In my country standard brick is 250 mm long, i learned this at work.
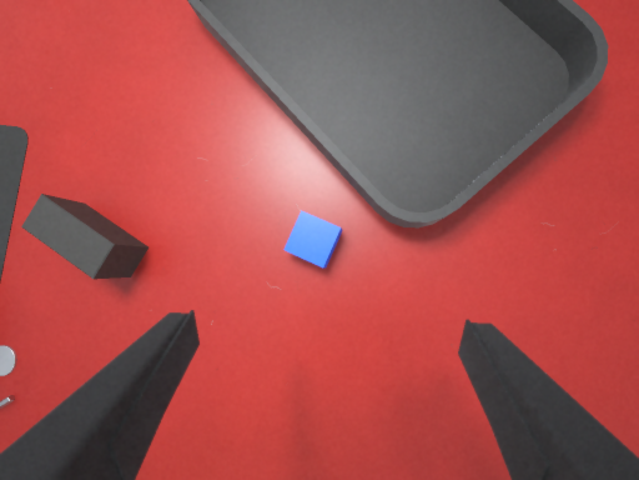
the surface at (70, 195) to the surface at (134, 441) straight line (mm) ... 267
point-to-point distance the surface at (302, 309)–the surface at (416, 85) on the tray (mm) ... 175
